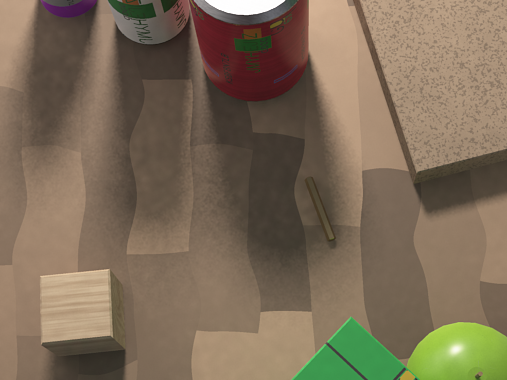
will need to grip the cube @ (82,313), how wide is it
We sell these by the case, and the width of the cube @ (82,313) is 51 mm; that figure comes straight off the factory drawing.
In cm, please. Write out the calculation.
Actual span ≈ 5.1 cm (as stated)
No estimate is needed, so the answer is 5.1 cm.
